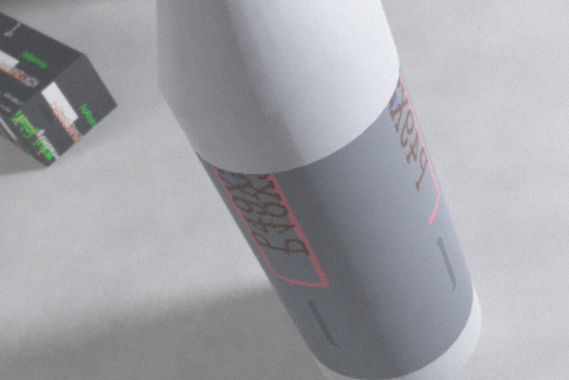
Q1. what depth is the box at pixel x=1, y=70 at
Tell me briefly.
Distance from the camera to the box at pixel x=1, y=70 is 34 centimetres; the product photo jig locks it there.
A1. It's 34 centimetres.

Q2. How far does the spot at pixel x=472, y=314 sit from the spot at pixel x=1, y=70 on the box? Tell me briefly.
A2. 20.4 centimetres

